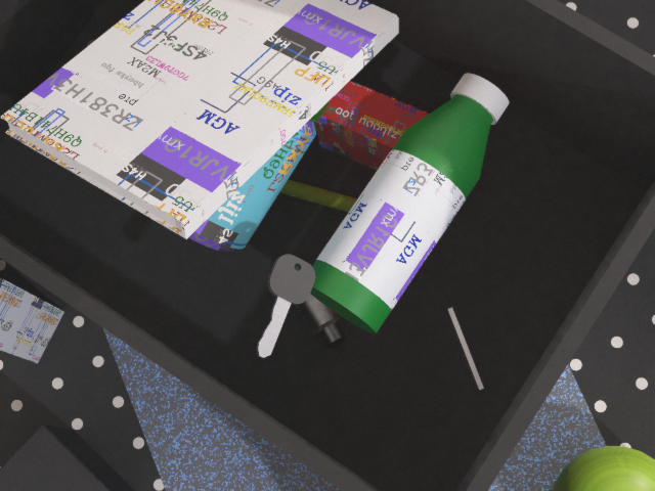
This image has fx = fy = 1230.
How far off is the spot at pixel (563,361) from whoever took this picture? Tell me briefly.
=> Around 578 mm.
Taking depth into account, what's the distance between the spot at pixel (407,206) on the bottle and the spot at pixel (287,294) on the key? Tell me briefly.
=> Estimated: 79 mm.
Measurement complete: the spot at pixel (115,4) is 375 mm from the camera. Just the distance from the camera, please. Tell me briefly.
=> 375 mm from the camera.
